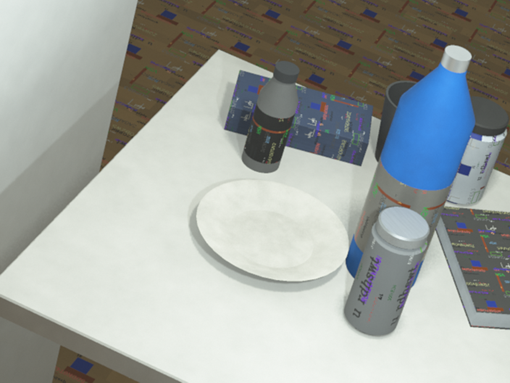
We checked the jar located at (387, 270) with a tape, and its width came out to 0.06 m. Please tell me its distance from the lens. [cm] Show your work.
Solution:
Real span ≈ 6.0 cm (given)
Opposite edges: (361, 261), (413, 281)
Span in pixels = √((413 − 361)² + (281 − 261)²) = 56 px
Focal length ≈ 1610 px
Depth = focal length × real span / span in pixels = 1610 × 6.0 / 56 = 172.5 cm
